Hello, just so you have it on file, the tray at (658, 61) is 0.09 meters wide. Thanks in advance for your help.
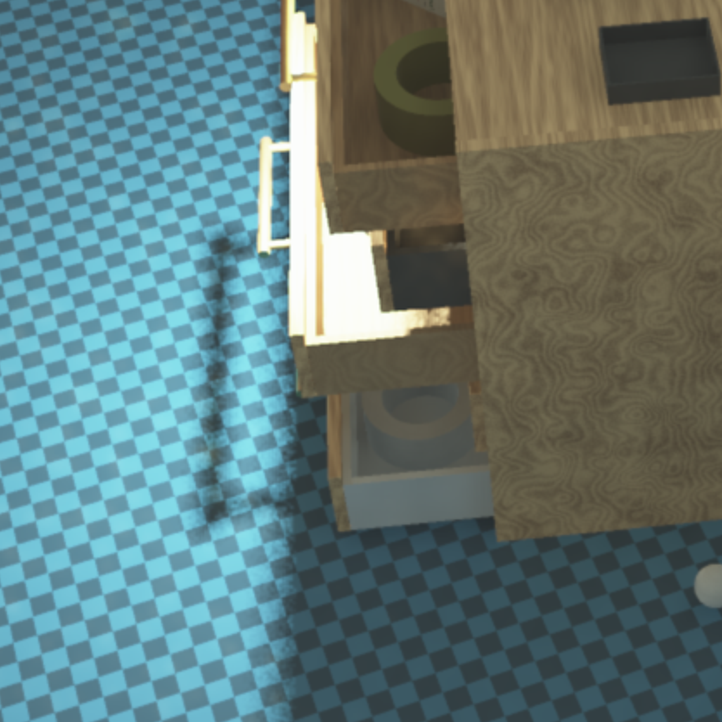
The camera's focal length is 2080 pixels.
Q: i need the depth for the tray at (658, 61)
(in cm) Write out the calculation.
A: True span: about 9.0 cm (from the question)
Edges: (603, 66), (715, 56)
Span in the image = sqrt((715 - 603)^2 + (66 - 56)^2) = 112 px
Depth = focal length * true span / span in the image = 2080 * 9.0 / 112 = 167.1 cm
